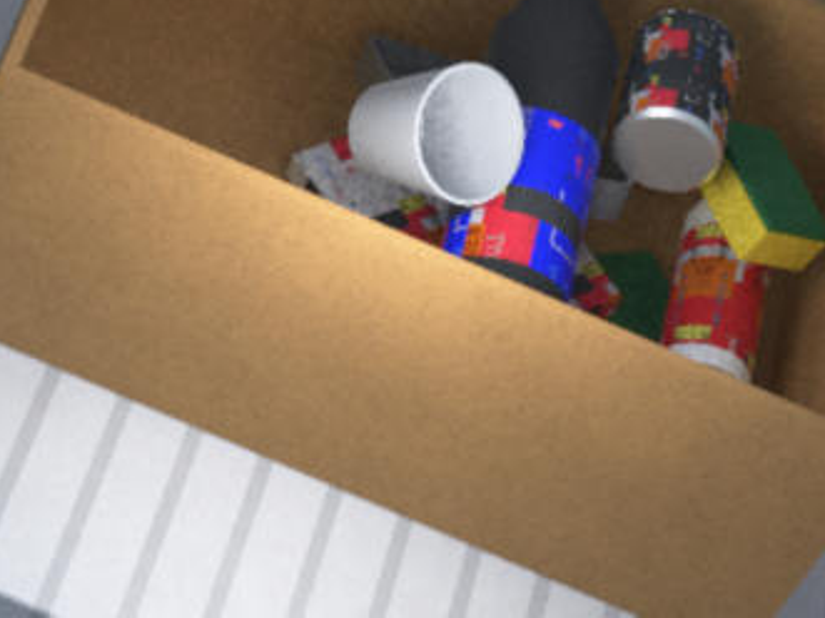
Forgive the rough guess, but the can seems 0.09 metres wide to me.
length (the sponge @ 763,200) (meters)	0.1
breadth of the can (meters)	0.07
